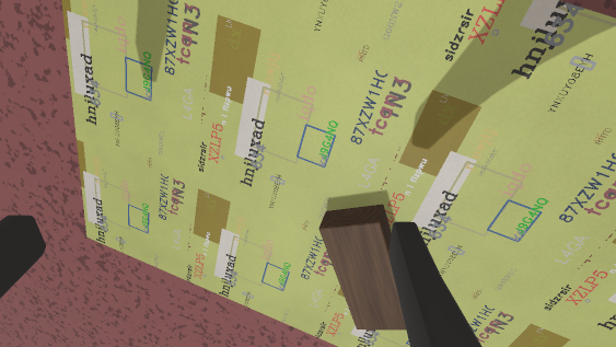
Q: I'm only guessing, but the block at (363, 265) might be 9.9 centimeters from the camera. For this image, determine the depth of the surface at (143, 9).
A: 11.4 centimeters
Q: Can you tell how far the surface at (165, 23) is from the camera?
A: 11.4 centimeters
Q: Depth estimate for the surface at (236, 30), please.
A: 10.8 centimeters
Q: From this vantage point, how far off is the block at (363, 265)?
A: 12.4 centimeters
